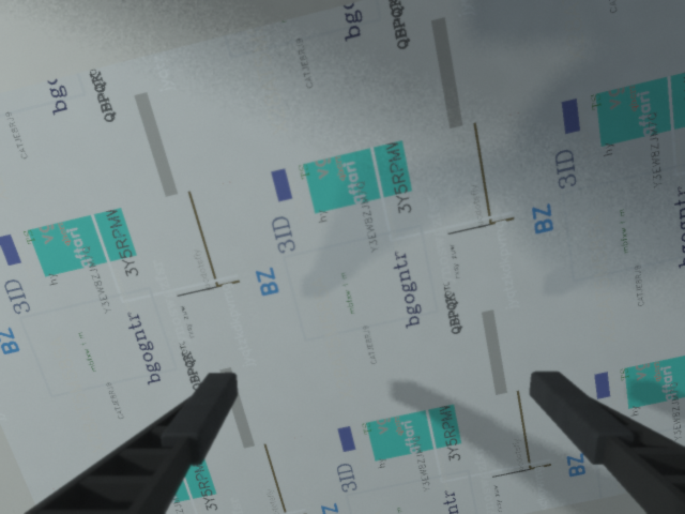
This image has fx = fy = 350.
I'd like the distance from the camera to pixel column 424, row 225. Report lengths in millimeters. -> Roughly 131 mm
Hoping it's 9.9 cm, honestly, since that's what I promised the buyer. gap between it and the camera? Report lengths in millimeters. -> Roughly 131 mm
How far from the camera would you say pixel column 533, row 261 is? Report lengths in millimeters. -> Roughly 134 mm
